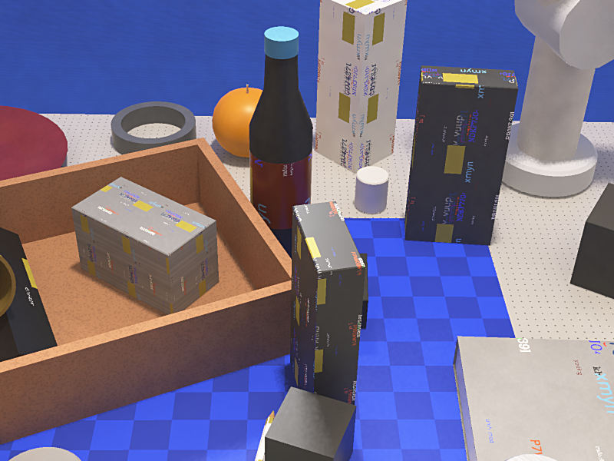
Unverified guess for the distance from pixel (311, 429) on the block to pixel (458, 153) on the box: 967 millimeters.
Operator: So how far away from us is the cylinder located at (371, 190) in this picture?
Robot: about 961 millimeters
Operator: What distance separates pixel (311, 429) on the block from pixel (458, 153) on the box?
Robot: about 334 millimeters
